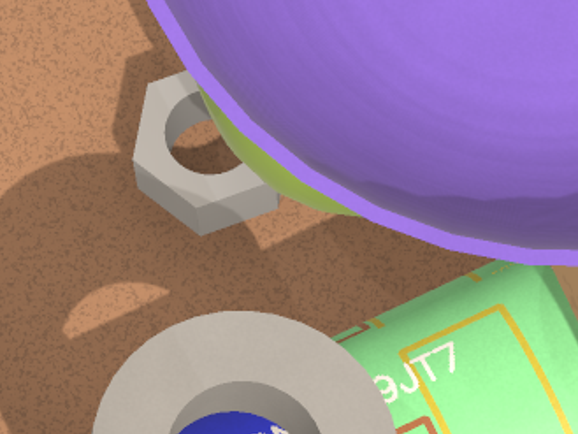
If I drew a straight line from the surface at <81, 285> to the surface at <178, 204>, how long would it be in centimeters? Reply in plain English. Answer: As the crow flies, the surface at <81, 285> to the surface at <178, 204> is 2.9 cm.
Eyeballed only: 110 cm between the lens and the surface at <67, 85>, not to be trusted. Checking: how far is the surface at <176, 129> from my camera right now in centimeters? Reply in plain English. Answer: The surface at <176, 129> is at a depth of 101.8 cm.
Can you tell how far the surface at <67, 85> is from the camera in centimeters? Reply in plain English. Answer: The z-distance from the camera to the surface at <67, 85> is 102.8 cm.
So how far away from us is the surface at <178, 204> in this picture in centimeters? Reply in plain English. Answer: Relative to the camera, the surface at <178, 204> sits at a depth of 100.5 cm.
